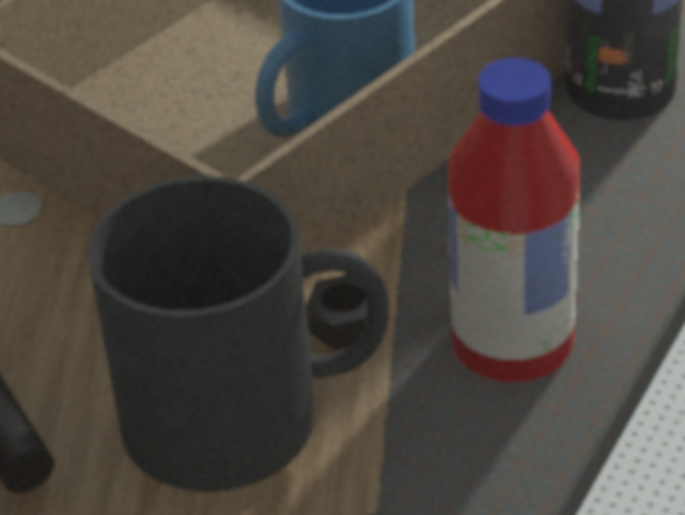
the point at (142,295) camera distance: 36 inches
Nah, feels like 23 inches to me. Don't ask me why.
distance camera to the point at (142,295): 36 inches
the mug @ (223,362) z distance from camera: 33.2 inches
